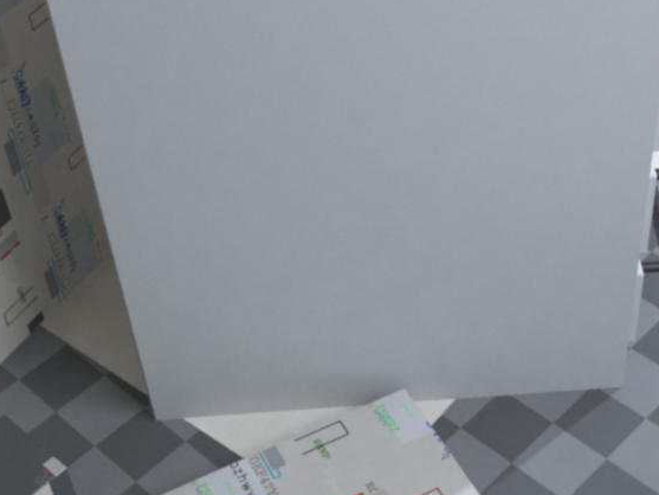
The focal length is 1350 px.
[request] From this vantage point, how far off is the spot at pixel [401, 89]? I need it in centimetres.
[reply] Around 73.4 centimeters.
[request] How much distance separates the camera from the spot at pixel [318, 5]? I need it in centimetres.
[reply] Around 69.3 centimeters.
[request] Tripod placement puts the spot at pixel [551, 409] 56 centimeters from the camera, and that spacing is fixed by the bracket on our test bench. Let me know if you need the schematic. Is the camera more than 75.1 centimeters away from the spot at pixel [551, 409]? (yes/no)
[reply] No.
